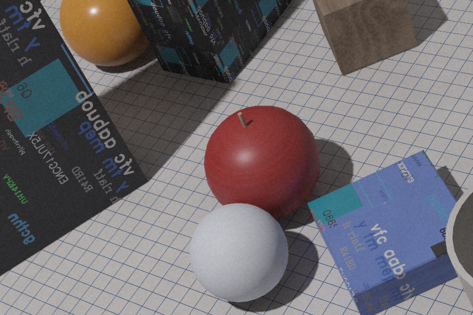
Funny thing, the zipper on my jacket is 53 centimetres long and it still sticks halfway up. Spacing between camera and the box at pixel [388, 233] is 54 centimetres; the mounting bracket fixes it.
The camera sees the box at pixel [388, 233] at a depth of 54 centimetres.
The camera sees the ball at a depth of 53 centimetres.
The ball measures 6 centimetres across.
